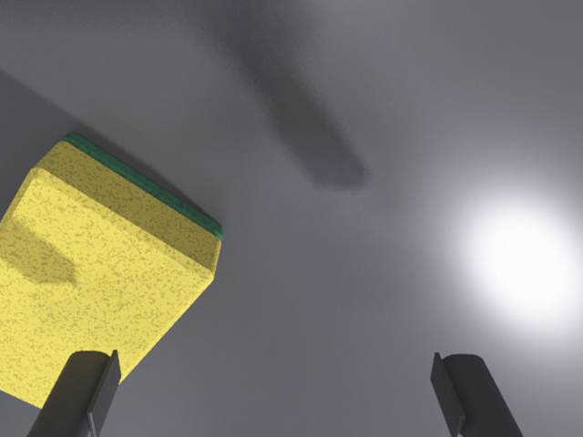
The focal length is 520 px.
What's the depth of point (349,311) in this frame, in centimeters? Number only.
19.1
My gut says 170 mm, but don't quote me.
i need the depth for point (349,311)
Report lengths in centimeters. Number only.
19.1
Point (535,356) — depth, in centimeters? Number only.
20.2
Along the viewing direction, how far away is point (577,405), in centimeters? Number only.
21.6
